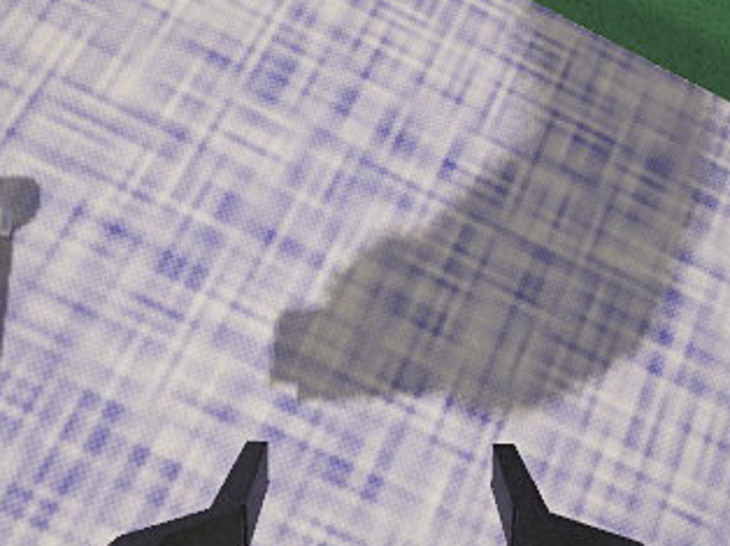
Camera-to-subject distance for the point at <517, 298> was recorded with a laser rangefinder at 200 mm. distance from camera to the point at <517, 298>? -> 200 mm.
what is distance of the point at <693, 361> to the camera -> Approx. 204 mm.
